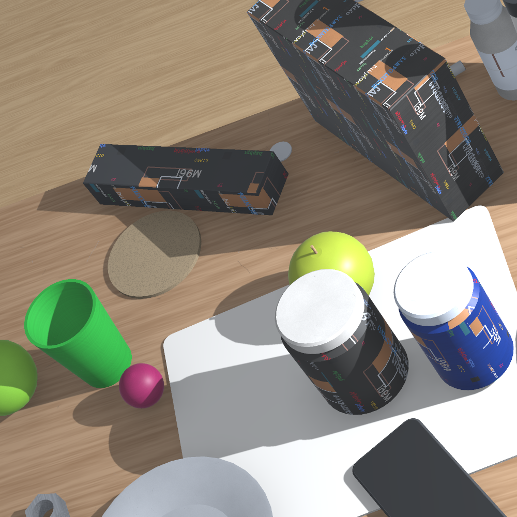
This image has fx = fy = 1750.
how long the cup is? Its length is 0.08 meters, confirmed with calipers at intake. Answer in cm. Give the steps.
Real span: about 8.0 cm (given)
So the length is 8.0 cm.
